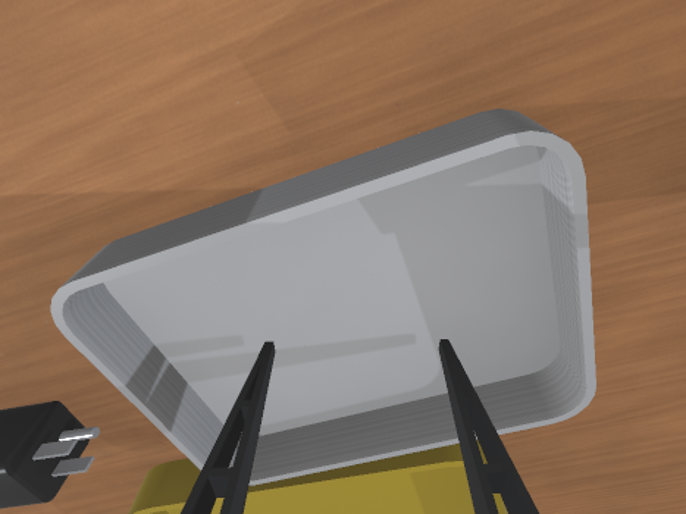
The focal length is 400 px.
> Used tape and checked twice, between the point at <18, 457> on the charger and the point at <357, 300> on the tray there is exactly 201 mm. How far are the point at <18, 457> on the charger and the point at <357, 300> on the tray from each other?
Between the point at <18, 457> on the charger and the point at <357, 300> on the tray, the distance is 201 mm.
